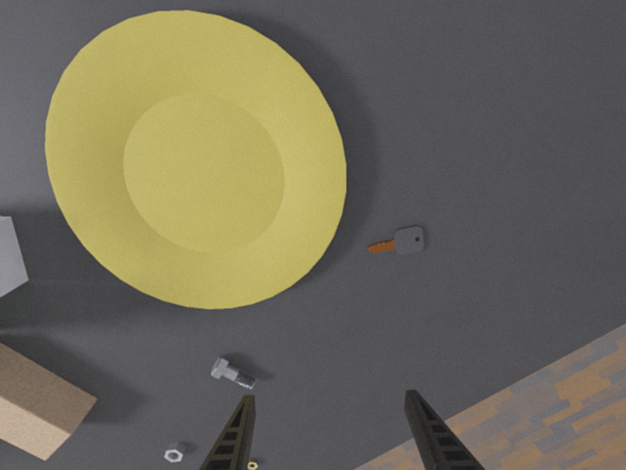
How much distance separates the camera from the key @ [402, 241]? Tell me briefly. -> About 0.248 m.
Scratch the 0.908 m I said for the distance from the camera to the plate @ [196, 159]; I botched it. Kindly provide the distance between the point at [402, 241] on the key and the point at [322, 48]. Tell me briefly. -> Just about 0.143 m.
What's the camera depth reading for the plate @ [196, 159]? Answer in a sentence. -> The plate @ [196, 159] sits about 0.223 m away.
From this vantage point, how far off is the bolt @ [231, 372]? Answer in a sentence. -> That's 0.28 m.
